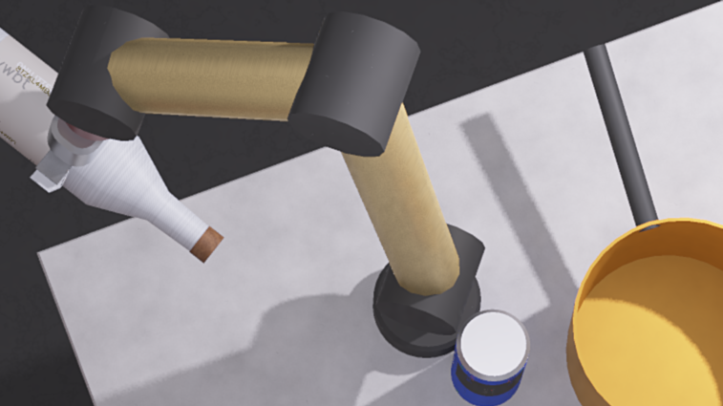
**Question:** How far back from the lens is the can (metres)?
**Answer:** 2.62

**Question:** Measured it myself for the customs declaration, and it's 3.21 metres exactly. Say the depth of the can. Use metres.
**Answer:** 3.21

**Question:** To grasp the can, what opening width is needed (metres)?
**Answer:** 0.08

